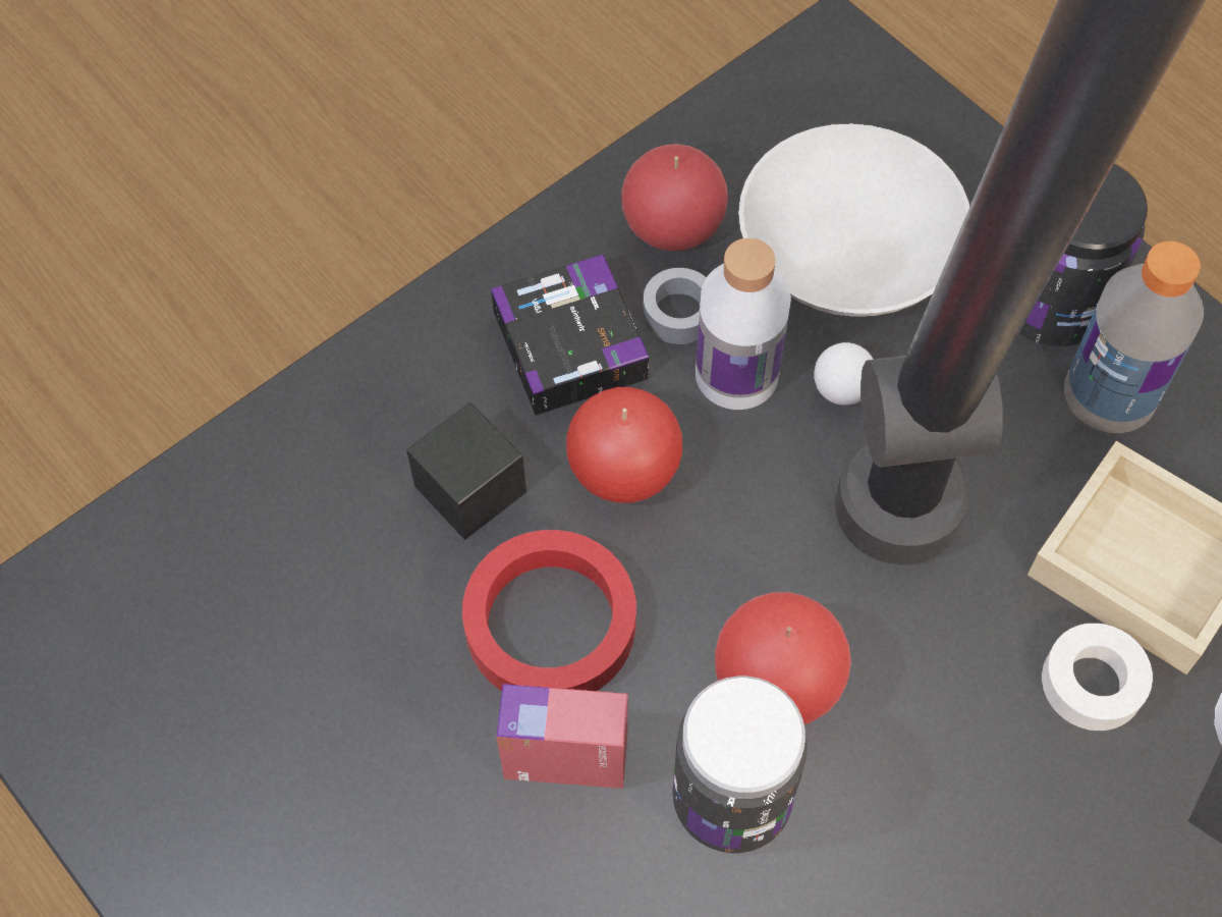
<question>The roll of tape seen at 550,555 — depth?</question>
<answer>106.5 centimetres</answer>
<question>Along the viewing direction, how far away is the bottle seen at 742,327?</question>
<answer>105 centimetres</answer>
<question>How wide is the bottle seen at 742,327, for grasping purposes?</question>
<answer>5.3 centimetres</answer>
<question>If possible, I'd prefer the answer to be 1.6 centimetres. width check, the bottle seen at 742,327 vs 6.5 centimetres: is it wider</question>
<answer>no</answer>
